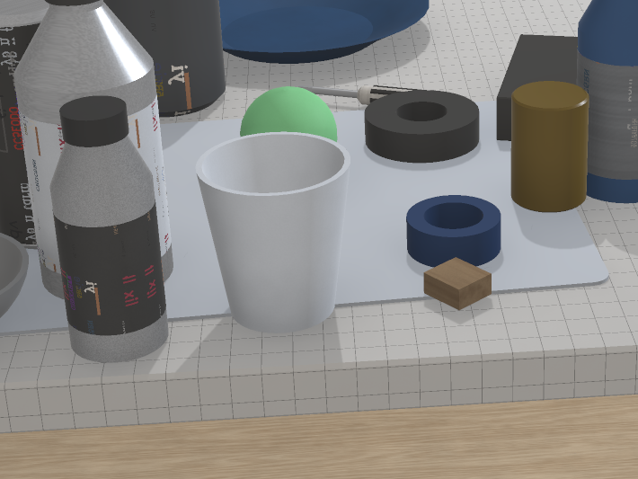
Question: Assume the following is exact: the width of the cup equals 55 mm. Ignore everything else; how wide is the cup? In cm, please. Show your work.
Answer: True size = 5.5 cm (as stated)
There's nothing to calculate: the width is 5.5 cm.
